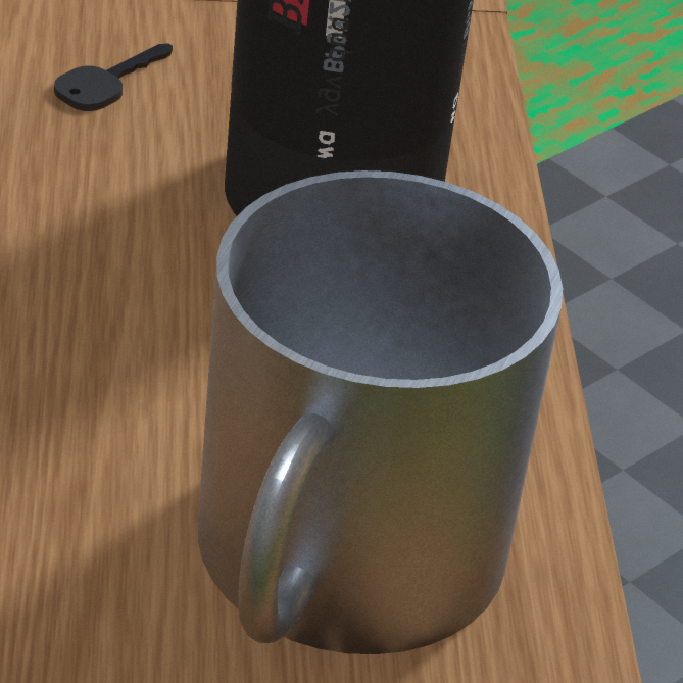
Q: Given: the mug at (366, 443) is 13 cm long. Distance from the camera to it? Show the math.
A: True span = 13.0 cm (as stated)
Edge pixels: (362, 653), (396, 172)
Span in the image = sqrt((396 - 362)**2 + (653 - 172)**2) = 482 px
Focal length ~ 2130 px
Distance = focal length * true span / span in the image = 2130 * 13.0 / 482 = 57.4 cm
